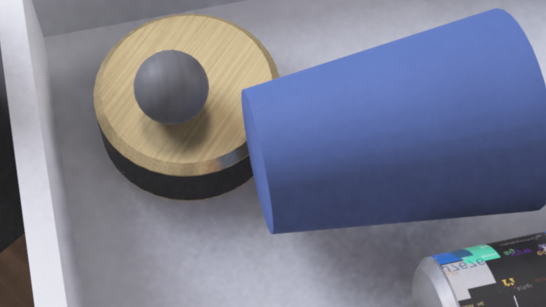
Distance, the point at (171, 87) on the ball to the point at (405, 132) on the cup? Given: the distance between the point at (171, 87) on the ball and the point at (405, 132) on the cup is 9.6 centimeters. 9.6 centimeters.
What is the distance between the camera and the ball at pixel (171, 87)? 40.9 centimeters.
